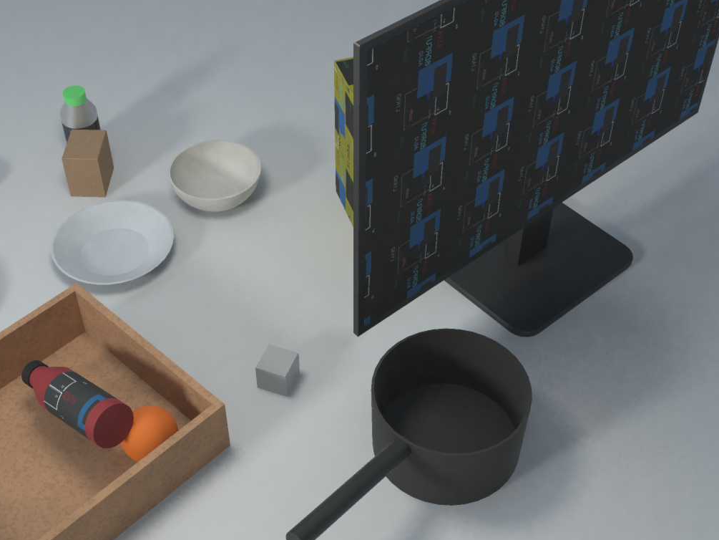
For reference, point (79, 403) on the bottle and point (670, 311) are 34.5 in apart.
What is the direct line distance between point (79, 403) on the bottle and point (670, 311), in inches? 34.5
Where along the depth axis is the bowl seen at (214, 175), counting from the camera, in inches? 73.6
